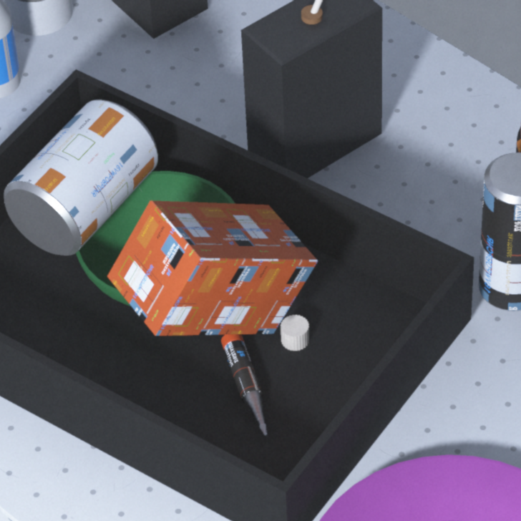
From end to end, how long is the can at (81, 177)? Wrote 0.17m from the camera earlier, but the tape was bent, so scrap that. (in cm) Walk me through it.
Depth ≈ 191.3 cm
Edges: (25, 235), (138, 119)
Size in the image = sqrt((138 - 25)^2 + (235 - 119)^2) = 162 px
Focal length ≈ 2460 px
Physical size = depth * size in the image / focal length = 191.3 * 162 / 2460 = 12.6 cm
